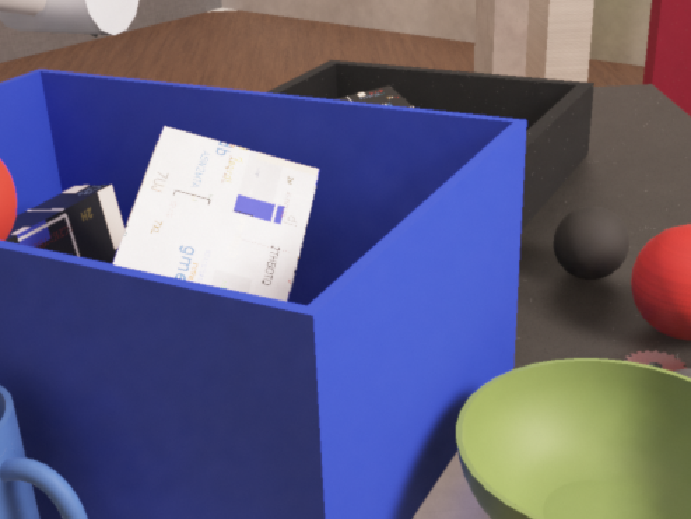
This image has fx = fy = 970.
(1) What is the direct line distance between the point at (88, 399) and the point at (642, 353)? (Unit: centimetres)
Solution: around 37 cm
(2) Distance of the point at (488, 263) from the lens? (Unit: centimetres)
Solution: around 55.8 cm
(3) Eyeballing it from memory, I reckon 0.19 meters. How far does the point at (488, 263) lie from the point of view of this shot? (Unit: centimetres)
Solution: around 55.8 cm
